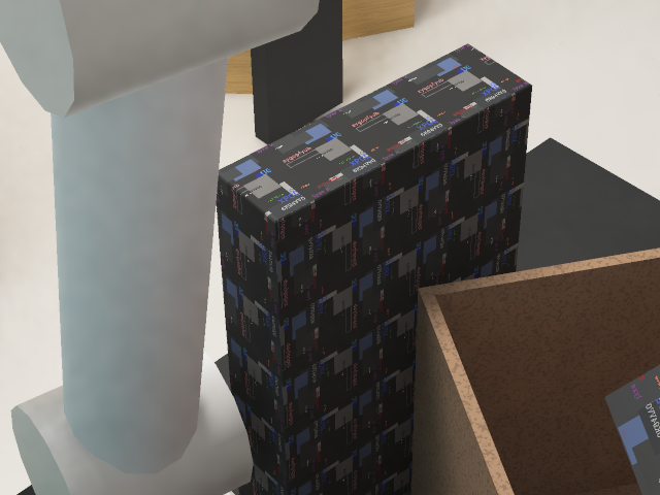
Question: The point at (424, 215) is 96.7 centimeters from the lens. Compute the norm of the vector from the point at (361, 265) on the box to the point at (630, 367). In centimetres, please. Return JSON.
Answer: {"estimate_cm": 21.3}

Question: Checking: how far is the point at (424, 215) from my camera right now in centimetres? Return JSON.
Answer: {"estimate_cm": 96.7}

